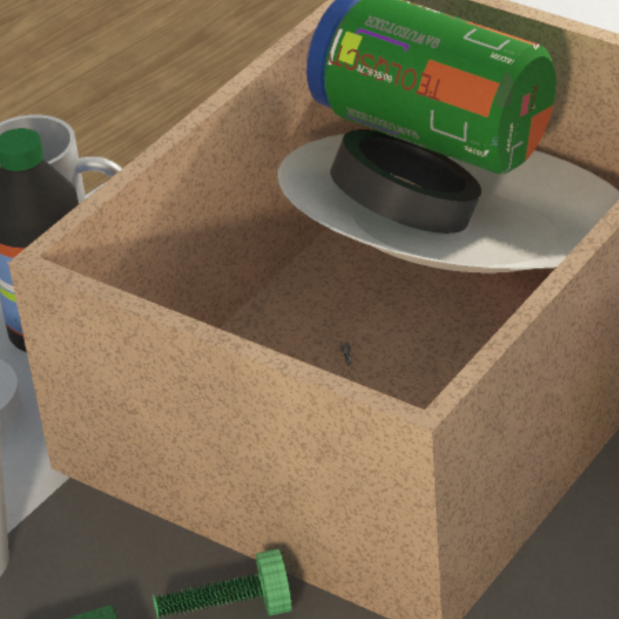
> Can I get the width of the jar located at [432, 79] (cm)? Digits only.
9
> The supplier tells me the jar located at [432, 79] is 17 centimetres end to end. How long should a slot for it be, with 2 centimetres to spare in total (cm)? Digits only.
19
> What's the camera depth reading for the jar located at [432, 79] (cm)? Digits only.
147
